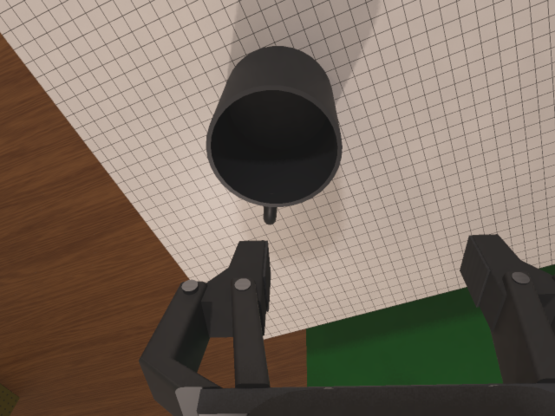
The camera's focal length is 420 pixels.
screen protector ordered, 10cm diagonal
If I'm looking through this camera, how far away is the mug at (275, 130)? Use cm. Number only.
34.9

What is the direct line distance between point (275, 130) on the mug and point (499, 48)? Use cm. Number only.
17.9

